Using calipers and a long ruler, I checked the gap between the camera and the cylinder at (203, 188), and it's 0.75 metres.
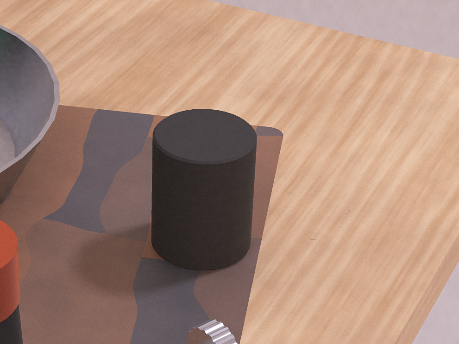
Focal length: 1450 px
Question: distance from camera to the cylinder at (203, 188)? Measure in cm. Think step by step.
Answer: Depth ≈ 75.0 cm (your figure)
No estimate is needed, so the answer is 75.0 cm.
